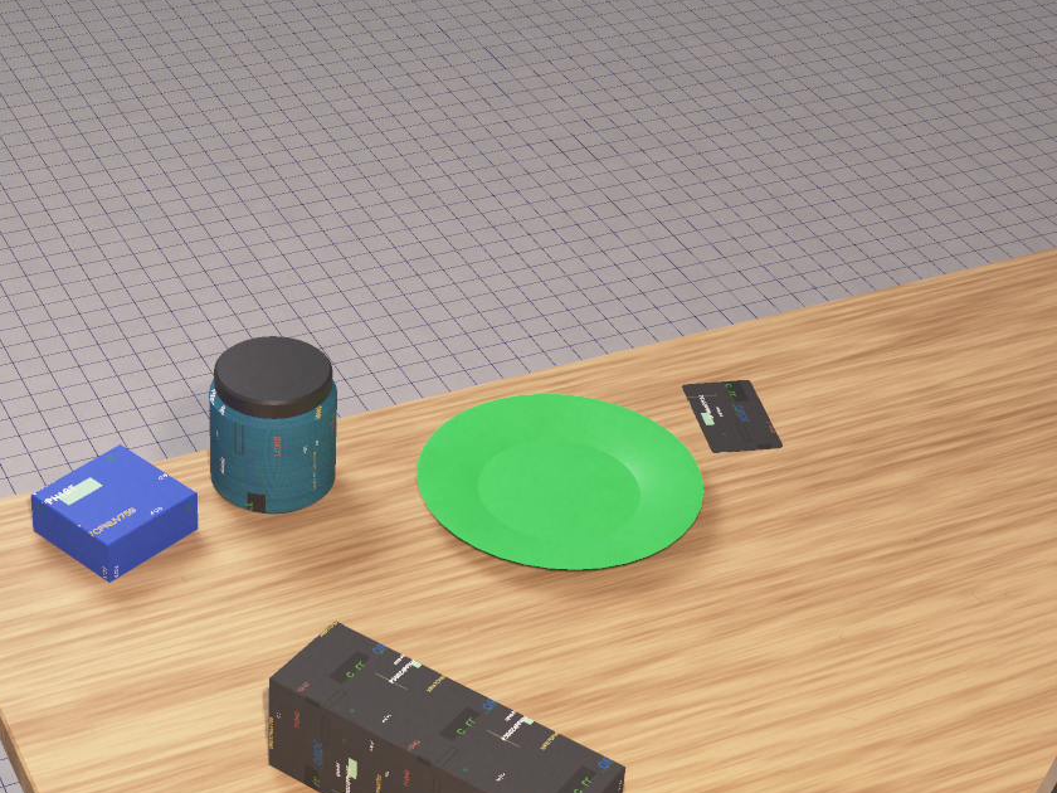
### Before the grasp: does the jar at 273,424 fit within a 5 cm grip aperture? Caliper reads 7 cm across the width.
no

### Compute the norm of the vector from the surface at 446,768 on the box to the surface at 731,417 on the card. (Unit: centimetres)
42 cm

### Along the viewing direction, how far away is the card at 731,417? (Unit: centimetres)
144 cm

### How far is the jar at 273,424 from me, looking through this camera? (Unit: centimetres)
130 cm

